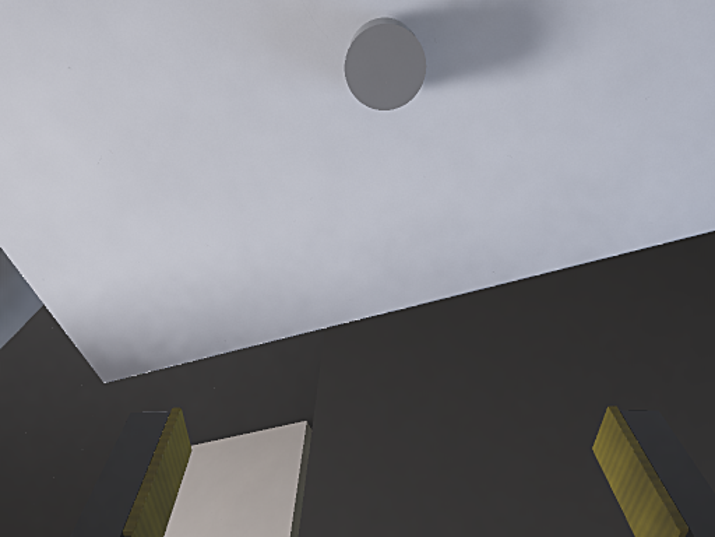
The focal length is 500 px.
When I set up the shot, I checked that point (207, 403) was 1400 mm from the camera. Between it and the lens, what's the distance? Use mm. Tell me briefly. The camera sees point (207, 403) at a depth of 1400 mm.
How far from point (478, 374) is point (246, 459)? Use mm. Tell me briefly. Taking depth into account, point (246, 459) and point (478, 374) are 884 mm apart.
